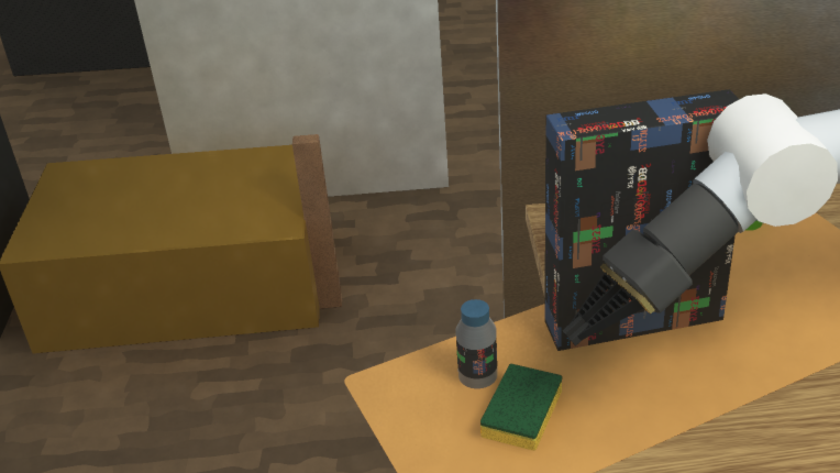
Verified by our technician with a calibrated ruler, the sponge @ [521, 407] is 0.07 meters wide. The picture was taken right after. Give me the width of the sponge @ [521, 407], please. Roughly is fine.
The stated value is 0.07 meters.

